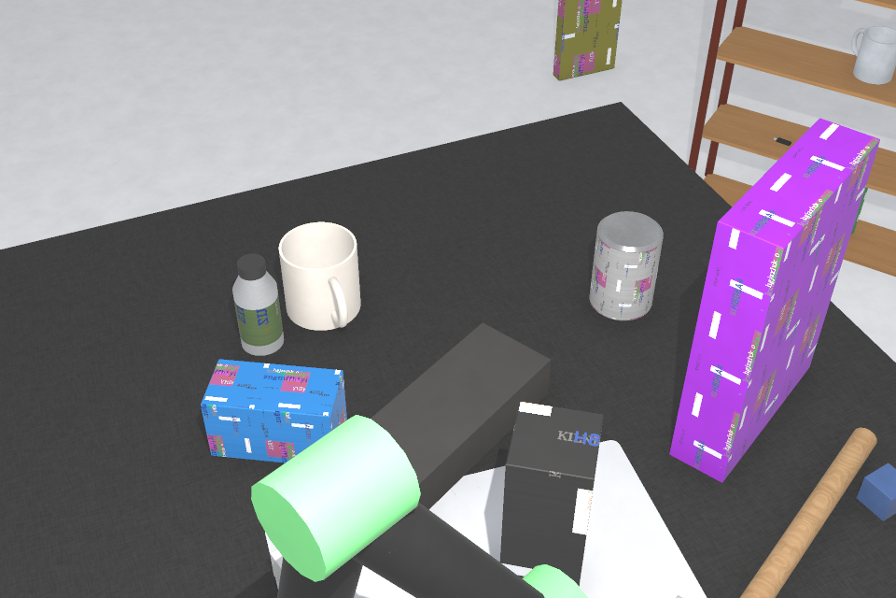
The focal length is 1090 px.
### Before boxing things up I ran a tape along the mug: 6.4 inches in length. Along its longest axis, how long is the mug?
6.4 inches.

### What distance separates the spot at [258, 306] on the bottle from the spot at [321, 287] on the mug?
3.9 inches.

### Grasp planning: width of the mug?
4.3 inches.

